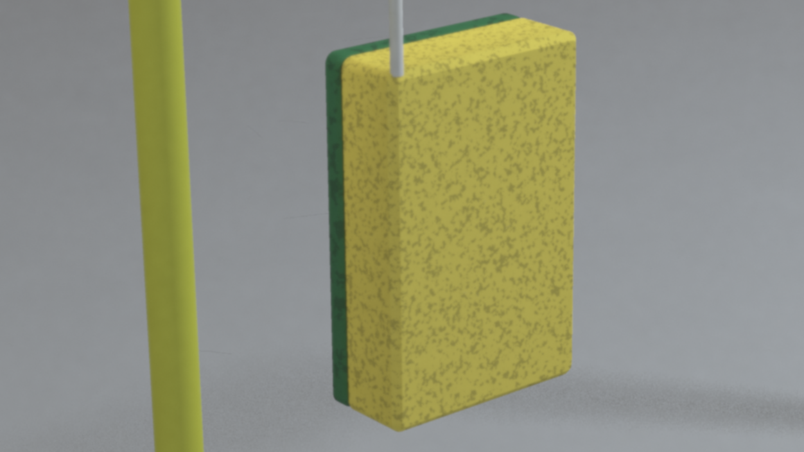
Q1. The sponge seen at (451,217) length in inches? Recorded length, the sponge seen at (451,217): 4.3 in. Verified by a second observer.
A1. 4.3 in

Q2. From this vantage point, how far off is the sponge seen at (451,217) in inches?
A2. 25.5 in

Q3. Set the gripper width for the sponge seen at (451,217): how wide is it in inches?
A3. 2.9 in

